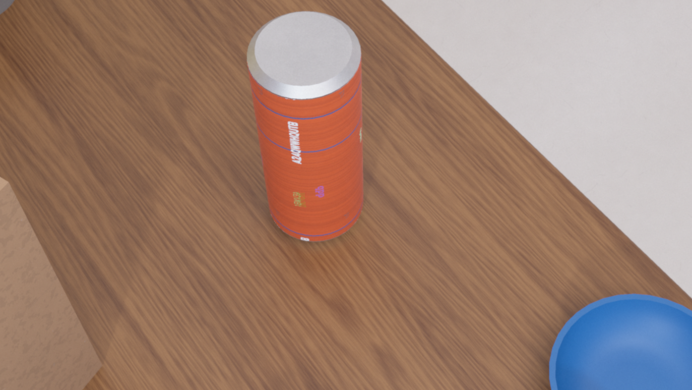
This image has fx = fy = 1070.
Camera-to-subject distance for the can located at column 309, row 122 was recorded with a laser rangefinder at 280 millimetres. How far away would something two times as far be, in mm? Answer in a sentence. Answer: That would be 560 millimetres.
